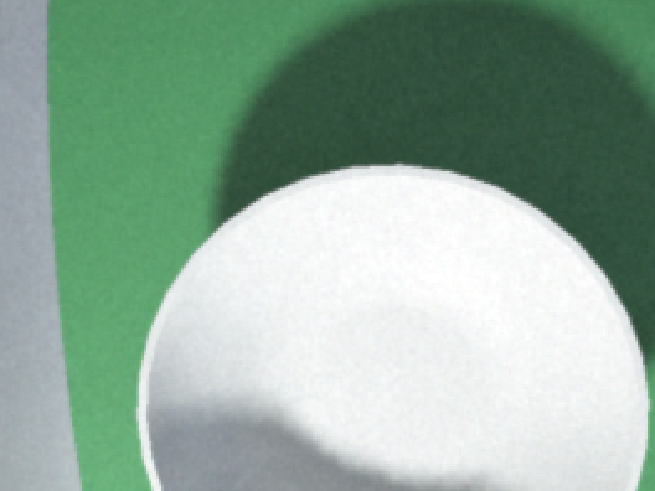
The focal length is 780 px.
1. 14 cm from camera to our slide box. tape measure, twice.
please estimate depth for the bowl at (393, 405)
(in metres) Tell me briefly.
Looks like 0.278 metres.
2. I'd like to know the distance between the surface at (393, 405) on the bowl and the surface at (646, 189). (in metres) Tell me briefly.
0.121 metres
